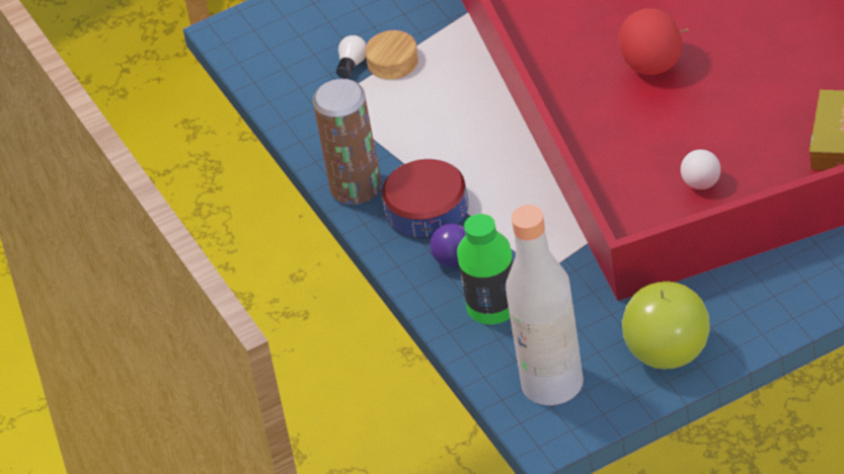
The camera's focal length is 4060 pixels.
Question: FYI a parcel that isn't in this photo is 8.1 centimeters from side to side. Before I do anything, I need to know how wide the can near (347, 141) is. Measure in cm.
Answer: 5 centimeters

